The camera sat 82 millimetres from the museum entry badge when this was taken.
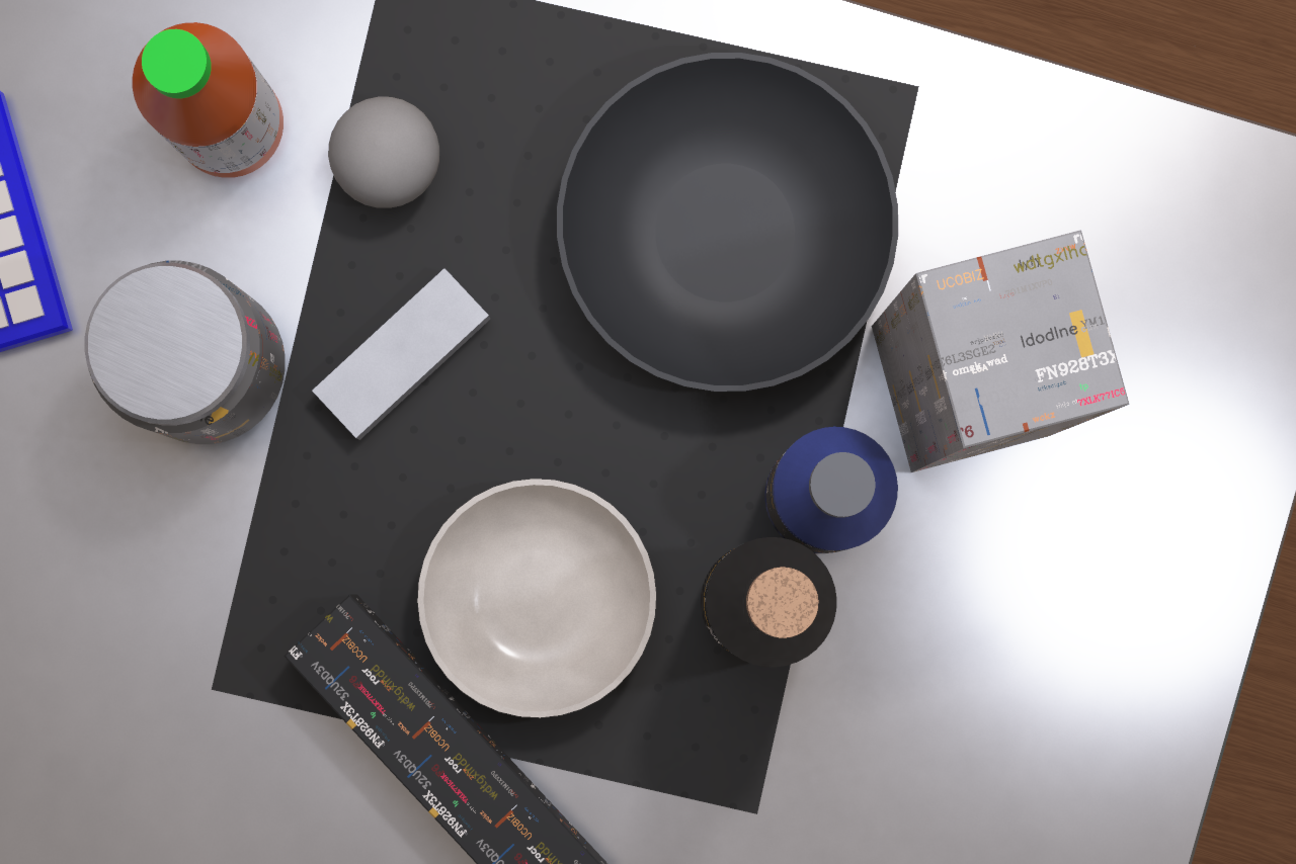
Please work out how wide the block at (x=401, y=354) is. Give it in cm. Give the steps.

Distance ≈ 128.3 cm
Endpoints: (379, 329), (425, 379)
Size in the image = √((425 - 379)² + (379 - 329)²) = 68 px
Focal length ≈ 2500 px
Actual size = distance · size in the image / focal length = 128.3 · 68 / 2500 = 3.5 cm
